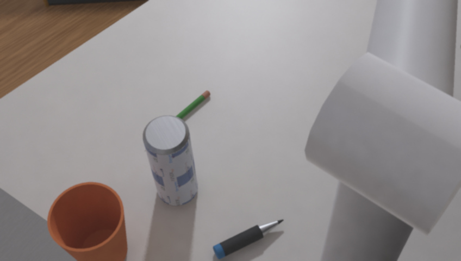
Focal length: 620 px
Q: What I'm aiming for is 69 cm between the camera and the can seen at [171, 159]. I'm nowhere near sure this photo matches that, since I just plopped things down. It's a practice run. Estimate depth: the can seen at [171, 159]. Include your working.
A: Physical size: about 5.0 cm
Endpoints: (150, 165), (192, 155)
Size in pixels = sqrt((192 - 150)^2 + (165 - 155)^2) = 43 px
Depth = focal length * physical size / size in pixels = 620 * 5.0 / 43 = 72.1 cm
